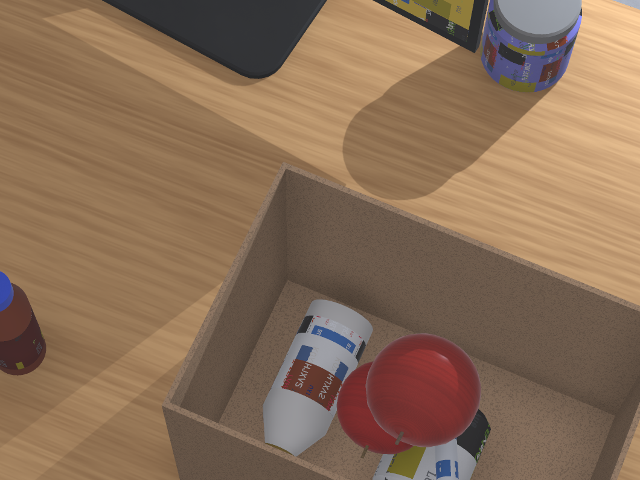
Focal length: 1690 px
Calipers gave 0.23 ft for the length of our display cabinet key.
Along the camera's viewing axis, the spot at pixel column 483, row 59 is 5 ft out.
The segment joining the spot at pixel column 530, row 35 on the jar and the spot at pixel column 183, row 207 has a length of 1 ft.
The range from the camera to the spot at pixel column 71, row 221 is 5 ft.
